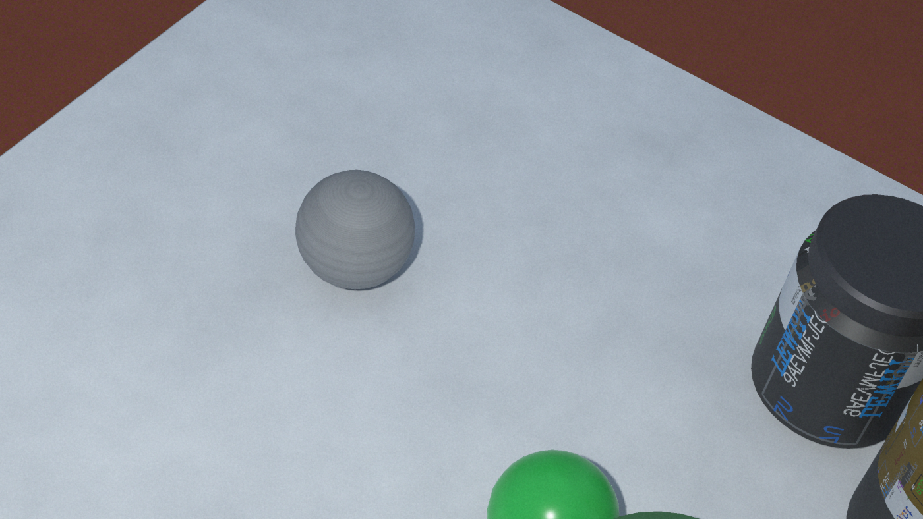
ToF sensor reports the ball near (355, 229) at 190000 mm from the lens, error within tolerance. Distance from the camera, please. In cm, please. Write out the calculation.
190000 mm can't be right, so I'll go by the picture.
True size ≈ 5.1 cm
Endpoints: (295, 229), (415, 229)
Size in the image = 415 − 295 = 120 px
Focal length ≈ 1540 px
Depth = focal length × true size / size in the image = 1540 × 5.1 / 120 = 65.4 cm
